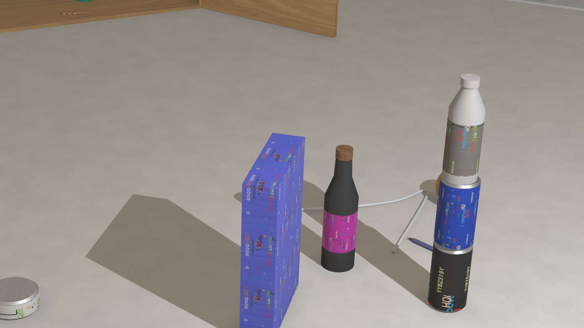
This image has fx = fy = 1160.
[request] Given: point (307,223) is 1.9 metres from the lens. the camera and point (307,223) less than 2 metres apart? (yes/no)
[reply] Yes.
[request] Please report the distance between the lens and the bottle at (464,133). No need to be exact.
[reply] Roughly 1.6 metres.
